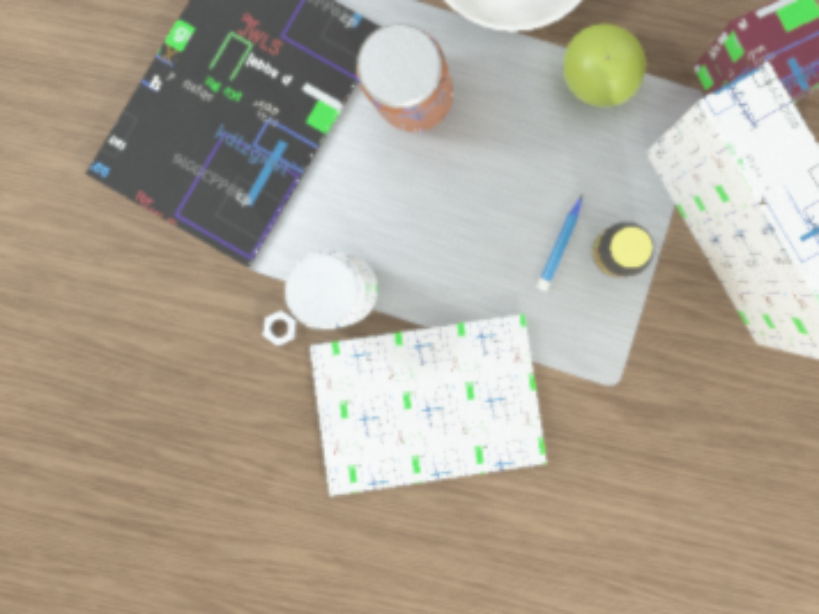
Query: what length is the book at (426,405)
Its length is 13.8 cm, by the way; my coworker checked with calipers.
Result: 13.8 cm
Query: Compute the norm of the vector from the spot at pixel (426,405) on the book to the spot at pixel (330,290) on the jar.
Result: 12 cm
